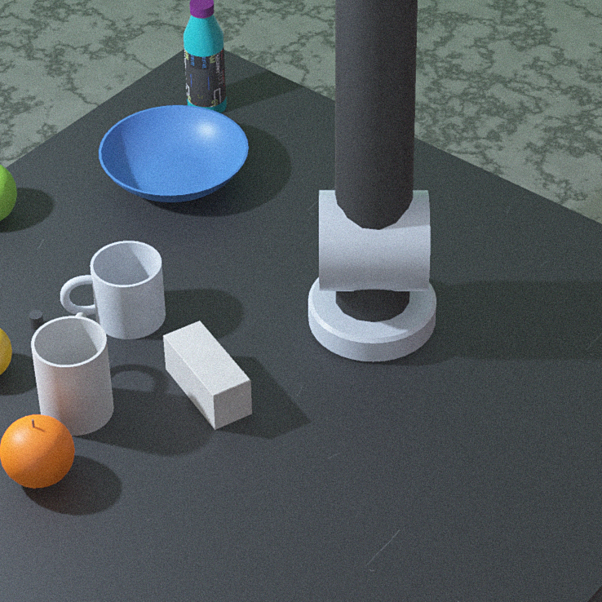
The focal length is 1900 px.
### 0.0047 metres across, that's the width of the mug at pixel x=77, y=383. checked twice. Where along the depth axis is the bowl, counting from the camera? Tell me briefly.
2.35 metres.

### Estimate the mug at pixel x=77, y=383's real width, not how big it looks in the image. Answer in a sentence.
That 0.0047 metres doesn't fit this picture. I'd estimate 0.08 metres.

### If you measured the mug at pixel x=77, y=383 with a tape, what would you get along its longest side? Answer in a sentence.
My estimate is 0.12 metres.

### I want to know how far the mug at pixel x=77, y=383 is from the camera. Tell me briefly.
1.95 metres from the camera.

